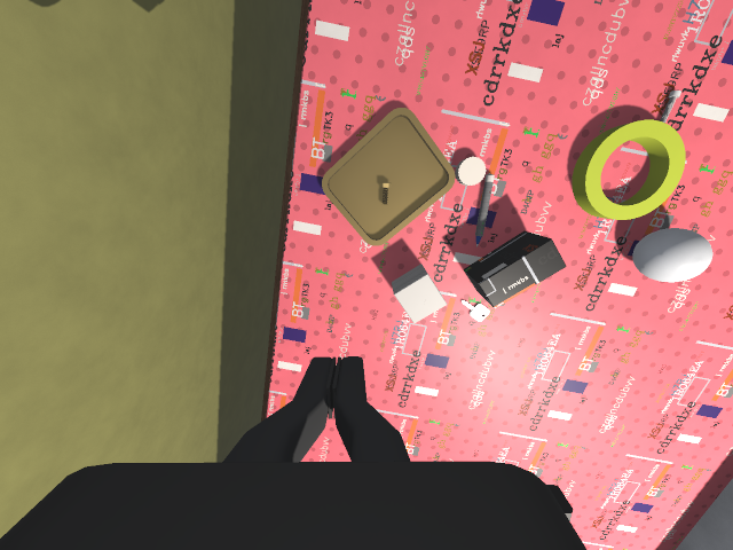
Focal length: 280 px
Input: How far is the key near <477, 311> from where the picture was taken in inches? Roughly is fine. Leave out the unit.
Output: 16
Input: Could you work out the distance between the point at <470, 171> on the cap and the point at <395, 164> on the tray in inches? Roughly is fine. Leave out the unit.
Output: 4
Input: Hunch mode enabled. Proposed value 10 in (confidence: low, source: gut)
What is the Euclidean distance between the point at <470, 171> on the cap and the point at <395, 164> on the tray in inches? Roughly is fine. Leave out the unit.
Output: 4
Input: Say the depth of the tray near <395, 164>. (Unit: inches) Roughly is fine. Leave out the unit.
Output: 14
